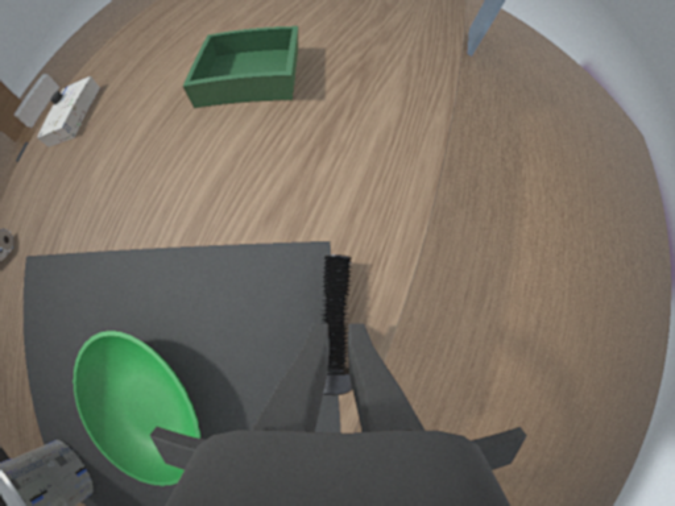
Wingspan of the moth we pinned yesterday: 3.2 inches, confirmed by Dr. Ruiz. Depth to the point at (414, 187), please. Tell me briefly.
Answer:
Looks like 8.6 inches.
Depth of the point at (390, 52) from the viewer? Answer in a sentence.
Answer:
It's roughly 10.2 inches from the lens.
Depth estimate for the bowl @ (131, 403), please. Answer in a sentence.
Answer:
That's 6 inches.
